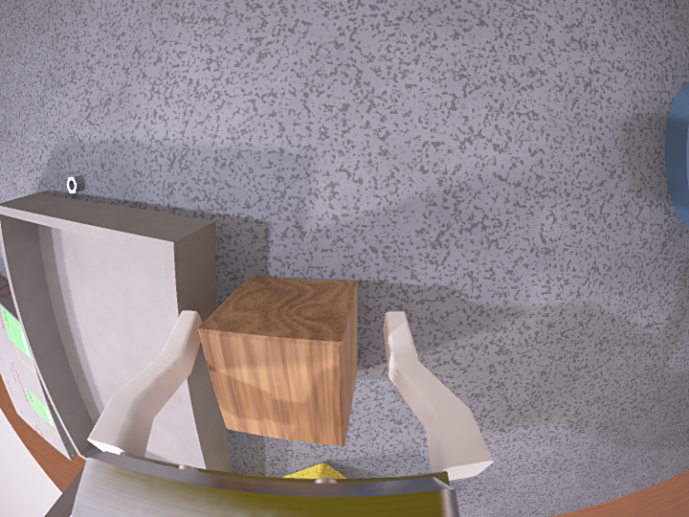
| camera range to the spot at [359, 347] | 16.4 centimetres |
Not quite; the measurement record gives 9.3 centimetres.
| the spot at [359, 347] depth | 9.3 centimetres |
